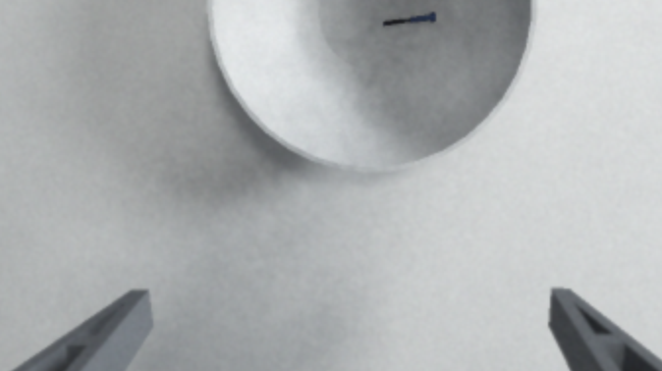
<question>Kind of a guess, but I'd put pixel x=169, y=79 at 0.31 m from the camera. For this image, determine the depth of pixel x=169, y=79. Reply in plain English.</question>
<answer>Seen from the camera, pixel x=169, y=79 lies at a depth of 0.371 m.</answer>
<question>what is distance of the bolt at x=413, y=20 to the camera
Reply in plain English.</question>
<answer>In camera coordinates, the bolt at x=413, y=20 has a depth of 0.326 m.</answer>
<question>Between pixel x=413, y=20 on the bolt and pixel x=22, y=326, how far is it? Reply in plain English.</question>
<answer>From pixel x=413, y=20 on the bolt to pixel x=22, y=326 it is 0.379 m.</answer>
